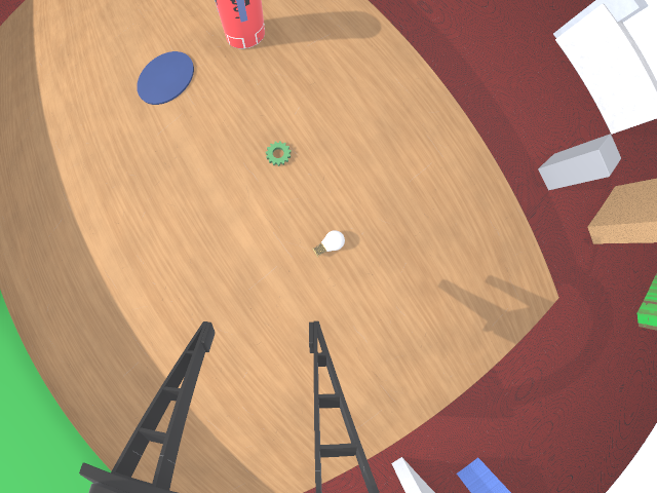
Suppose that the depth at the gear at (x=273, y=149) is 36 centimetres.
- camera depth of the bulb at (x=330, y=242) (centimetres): 35.3
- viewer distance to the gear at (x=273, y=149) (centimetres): 36
